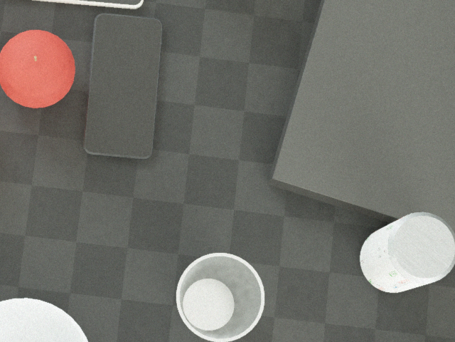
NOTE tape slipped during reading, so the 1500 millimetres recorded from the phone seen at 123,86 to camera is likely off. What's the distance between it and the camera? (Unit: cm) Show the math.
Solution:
Physical size ≈ 14.8 cm
Edge pixels: (117, 156), (130, 15)
Apparent size = sqrt((130 - 117)^2 + (156 - 15)^2) = 142 px
Focal length ≈ 1290 px
Distance from the camera = focal length * physical size / apparent size = 1290 * 14.8 / 142 = 134.5 cm
